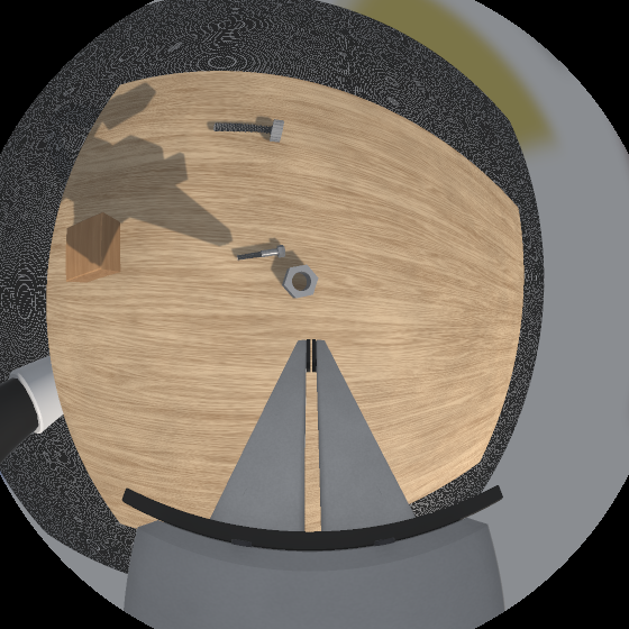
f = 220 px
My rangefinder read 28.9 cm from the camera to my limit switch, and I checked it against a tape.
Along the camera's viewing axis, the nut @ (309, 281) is 18.6 cm out.
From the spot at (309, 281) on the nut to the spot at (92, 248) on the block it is 19.1 cm.
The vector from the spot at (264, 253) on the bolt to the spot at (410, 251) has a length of 16.1 cm.
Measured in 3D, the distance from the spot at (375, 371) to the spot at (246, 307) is 14.8 cm.
